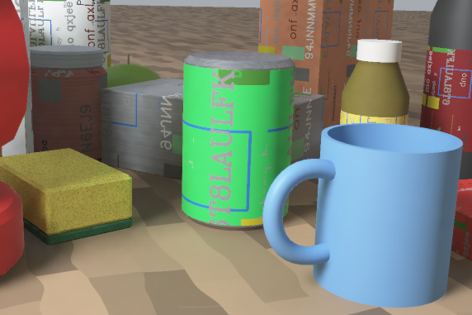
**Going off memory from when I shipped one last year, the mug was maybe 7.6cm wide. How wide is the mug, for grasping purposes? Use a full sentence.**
The span of the mug from edge to edge is 9.8cm.

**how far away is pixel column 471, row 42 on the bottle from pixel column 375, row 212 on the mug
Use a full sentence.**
Pixel column 375, row 212 on the mug and pixel column 471, row 42 on the bottle are 21.5cm apart.

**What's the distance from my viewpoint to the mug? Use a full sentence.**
The mug has a depth from the camera of 32.8cm.

